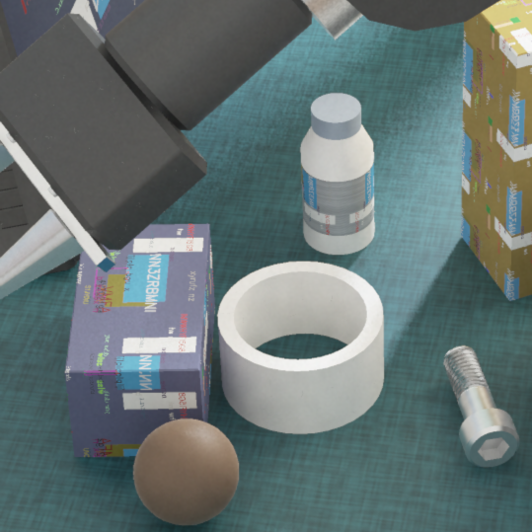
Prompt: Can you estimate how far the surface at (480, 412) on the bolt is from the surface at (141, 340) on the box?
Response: 0.2 meters

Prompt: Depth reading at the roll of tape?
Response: 1.4 meters

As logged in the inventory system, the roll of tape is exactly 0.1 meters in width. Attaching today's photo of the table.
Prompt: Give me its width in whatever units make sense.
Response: 0.1 meters

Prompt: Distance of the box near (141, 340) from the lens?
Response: 1.5 meters

